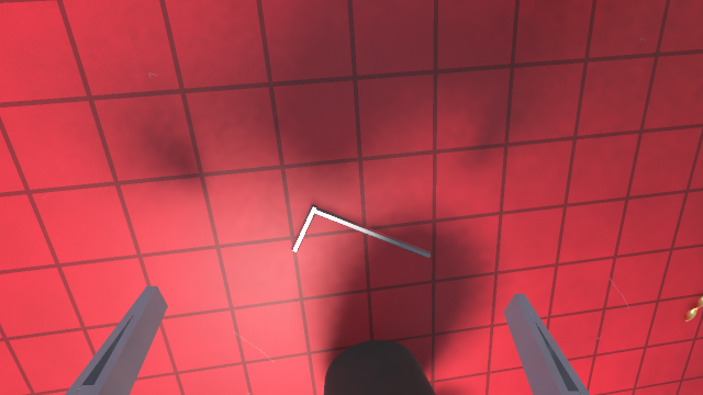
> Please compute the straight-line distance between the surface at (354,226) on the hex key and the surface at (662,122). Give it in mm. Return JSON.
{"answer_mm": 148}
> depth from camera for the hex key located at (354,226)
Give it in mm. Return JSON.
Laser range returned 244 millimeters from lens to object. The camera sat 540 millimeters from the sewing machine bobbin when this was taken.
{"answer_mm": 244}
